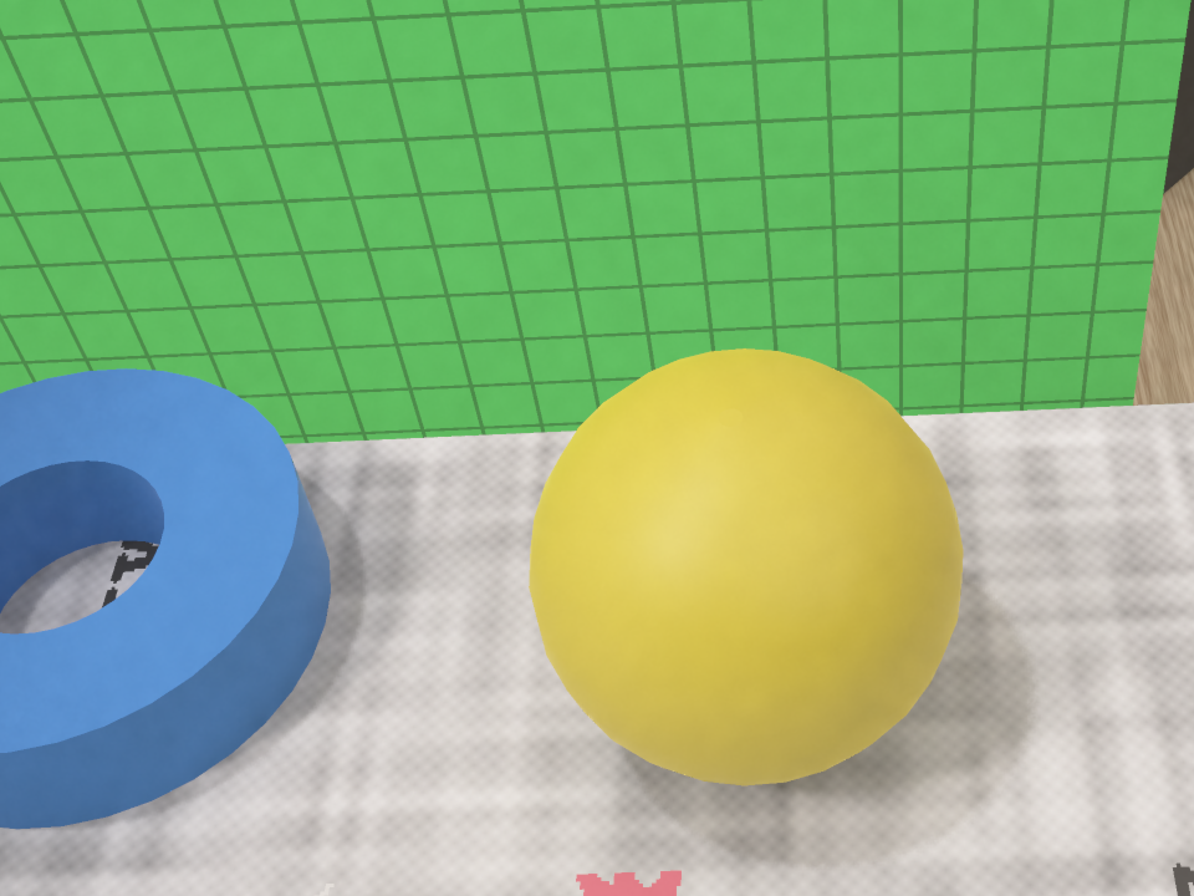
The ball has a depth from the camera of 19.9 centimetres.
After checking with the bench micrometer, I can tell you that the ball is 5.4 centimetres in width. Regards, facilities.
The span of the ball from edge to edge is 5.4 centimetres.
